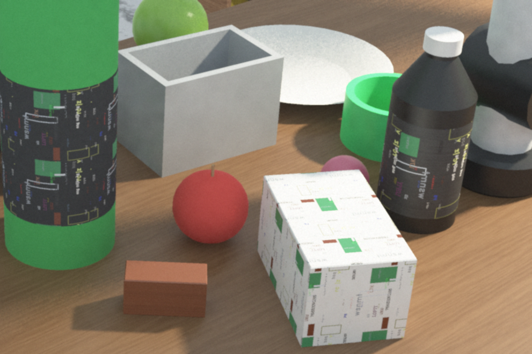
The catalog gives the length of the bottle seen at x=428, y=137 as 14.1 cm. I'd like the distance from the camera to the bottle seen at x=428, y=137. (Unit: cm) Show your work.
Physical size = 14.1 cm (as stated)
Edge pixels: (410, 232), (446, 27)
Apparent size = sqrt((446 - 410)^2 + (232 - 27)^2) = 208 px
Focal length: about 1230 px
Distance from the camera = focal length * physical size / apparent size = 1230 * 14.1 / 208 = 83.4 cm
